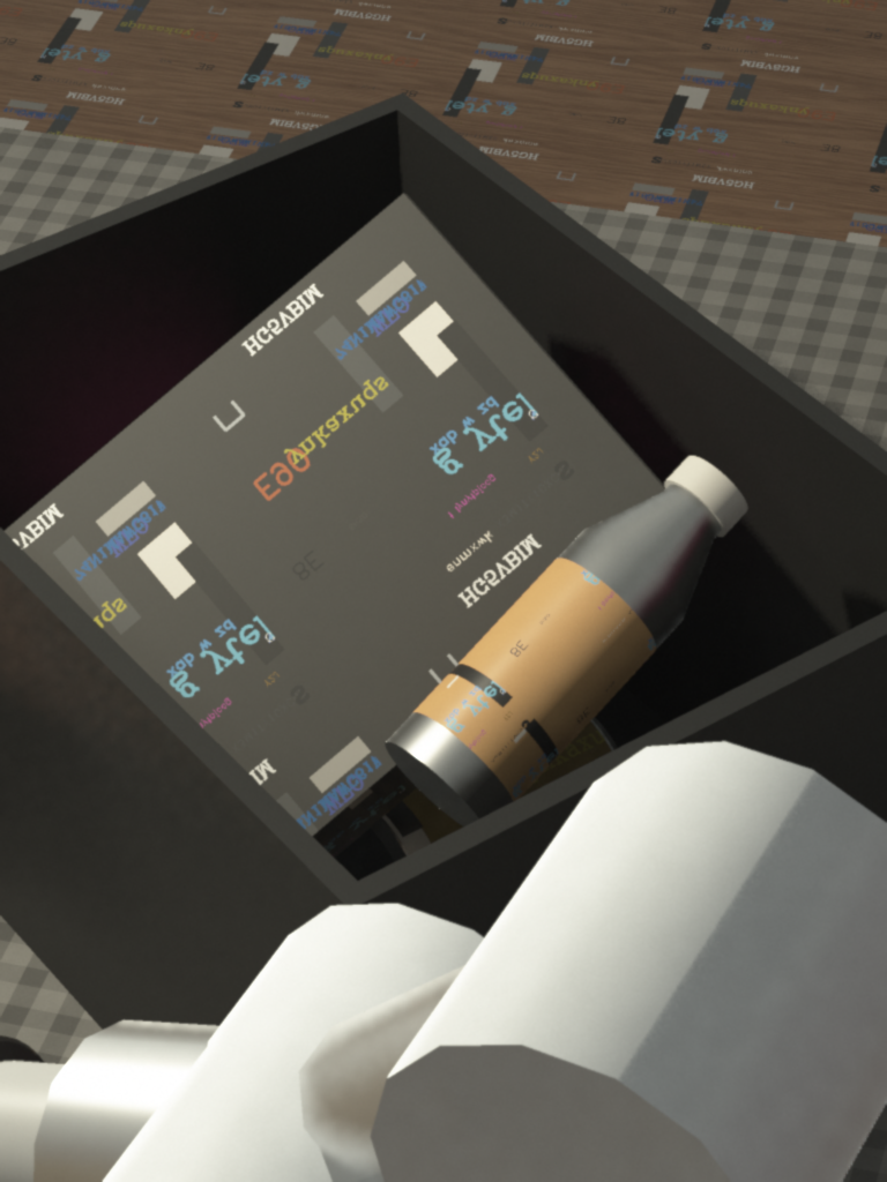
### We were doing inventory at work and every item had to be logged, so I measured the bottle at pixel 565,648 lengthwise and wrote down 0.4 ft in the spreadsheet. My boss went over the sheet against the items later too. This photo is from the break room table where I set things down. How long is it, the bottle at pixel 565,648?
0.4 ft

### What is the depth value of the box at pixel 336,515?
approximately 3.6 ft

